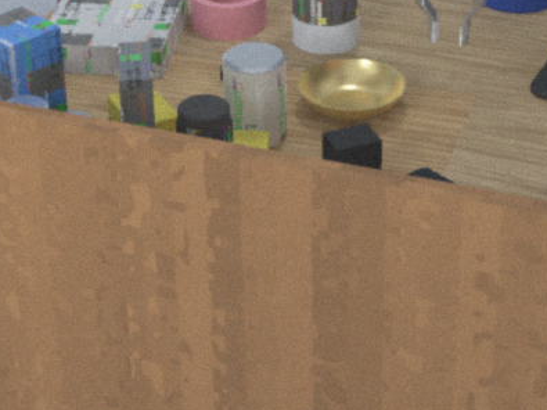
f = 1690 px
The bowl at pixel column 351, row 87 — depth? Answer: 2.1 meters.
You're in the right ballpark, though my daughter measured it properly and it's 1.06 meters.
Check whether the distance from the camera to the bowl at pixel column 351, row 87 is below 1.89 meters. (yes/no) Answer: Yes.
